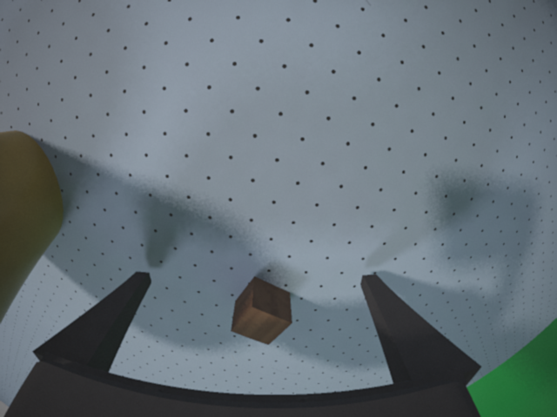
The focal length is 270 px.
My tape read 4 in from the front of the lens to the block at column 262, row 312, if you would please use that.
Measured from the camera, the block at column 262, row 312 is 4 in away.
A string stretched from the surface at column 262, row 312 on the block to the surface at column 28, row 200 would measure 4.2 in.
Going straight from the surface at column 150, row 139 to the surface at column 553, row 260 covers 10.7 in.
